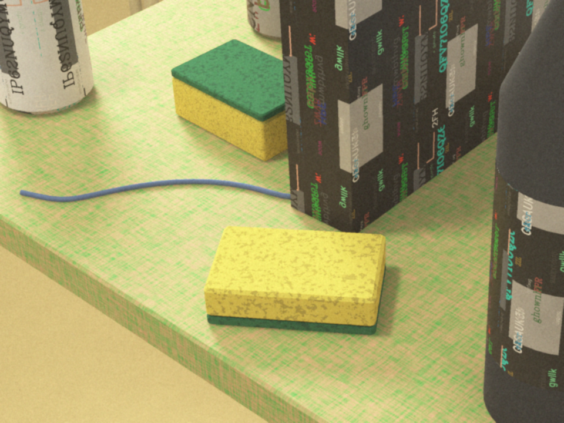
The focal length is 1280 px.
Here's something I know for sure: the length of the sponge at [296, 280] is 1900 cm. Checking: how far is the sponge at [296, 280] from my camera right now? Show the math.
1900 cm can't be right, so I'll go by the picture.
Real span ≈ 10.1 cm
Edges: (209, 273), (383, 285)
Span in the image = sqrt((383 - 209)^2 + (285 - 273)^2) = 174 px
Distance from the camera = focal length * real span / span in the image = 1280 * 10.1 / 174 = 74.3 cm
